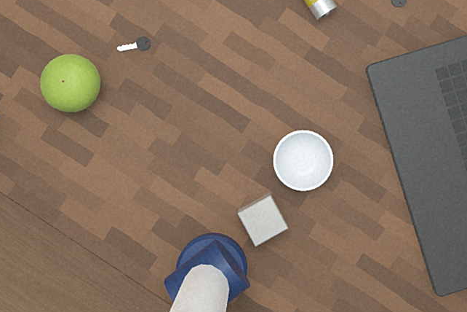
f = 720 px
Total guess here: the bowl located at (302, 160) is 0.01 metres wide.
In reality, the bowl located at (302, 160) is 0.079 metres wide.
